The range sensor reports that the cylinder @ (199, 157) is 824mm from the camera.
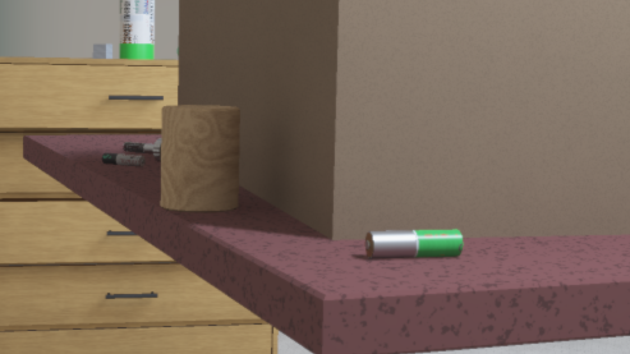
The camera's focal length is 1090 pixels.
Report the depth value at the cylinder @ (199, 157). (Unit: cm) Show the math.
Distance from the camera ≈ 82.4 cm (given)
Answer: 82.4 cm
